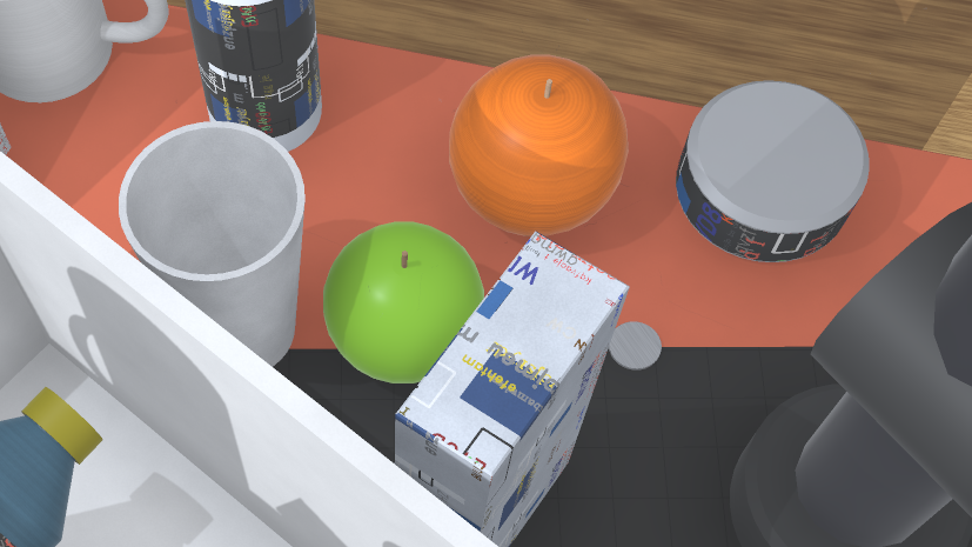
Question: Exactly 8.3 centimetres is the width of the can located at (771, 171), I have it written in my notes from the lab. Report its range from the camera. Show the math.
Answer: Actual size ≈ 8.3 cm (as stated)
Endpoints: (690, 131), (851, 211)
Size in the image = √((851 − 690)² + (211 − 131)²) = 180 px
Focal length ≈ 1320 px
Distance = focal length × actual size ÷ size in the image = 1320 × 8.3 ÷ 180 = 60.9 cm
